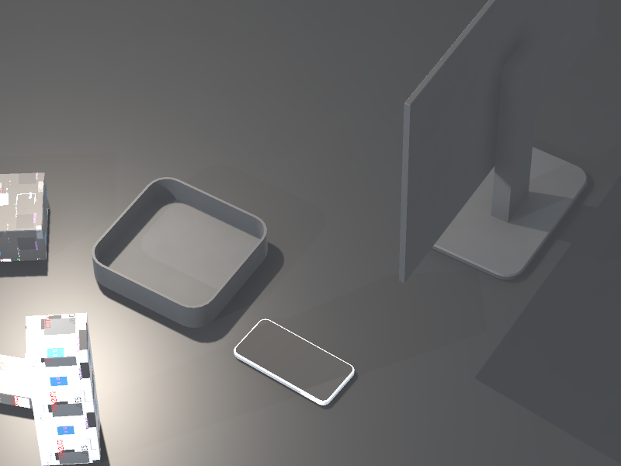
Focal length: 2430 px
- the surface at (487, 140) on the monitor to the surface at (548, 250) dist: 0.2 meters
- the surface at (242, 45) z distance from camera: 3.38 meters
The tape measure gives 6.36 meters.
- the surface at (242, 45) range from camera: 6.36 meters
